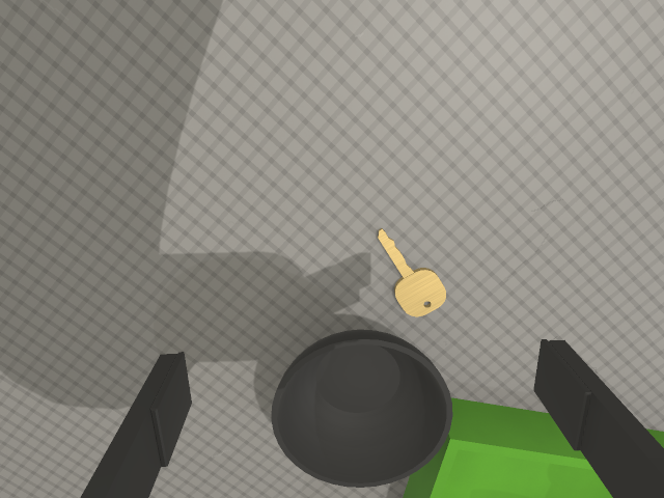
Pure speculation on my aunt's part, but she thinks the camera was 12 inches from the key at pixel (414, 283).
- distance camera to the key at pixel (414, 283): 10 inches
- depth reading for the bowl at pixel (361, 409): 11 inches
